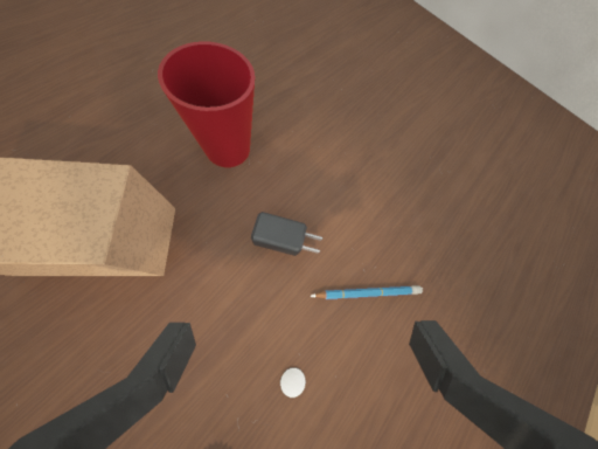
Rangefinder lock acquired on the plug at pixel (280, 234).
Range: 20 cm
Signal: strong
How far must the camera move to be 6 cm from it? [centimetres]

14

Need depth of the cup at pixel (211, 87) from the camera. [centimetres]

20.5

